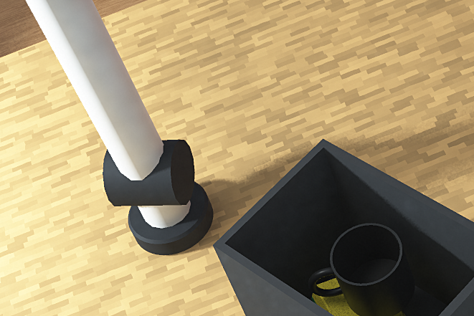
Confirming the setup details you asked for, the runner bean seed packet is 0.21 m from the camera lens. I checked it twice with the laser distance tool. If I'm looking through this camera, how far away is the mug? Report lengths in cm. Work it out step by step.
True size ≈ 11.6 cm
Opposite edges: (331, 251), (414, 291)
Size in the image = √((414 - 331)² + (291 - 251)²) = 92 px
Focal length ≈ 1270 px
Depth = focal length · true size / size in the image = 1270 · 11.6 / 92 = 160.1 cm
